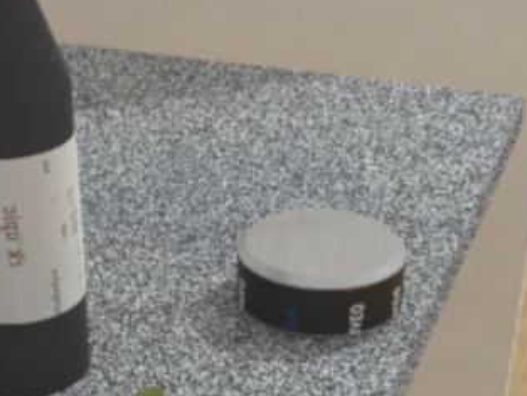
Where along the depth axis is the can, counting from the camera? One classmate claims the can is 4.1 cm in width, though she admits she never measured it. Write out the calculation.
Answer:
Physical size ≈ 8.0 cm
Opposite edges: (238, 269), (403, 278)
Size in the image = √((403 - 238)² + (278 - 269)²) = 165 px
Focal length ≈ 1110 px
Depth = focal length · physical size / size in the image = 1110 · 8.0 / 165 = 53.8 cm
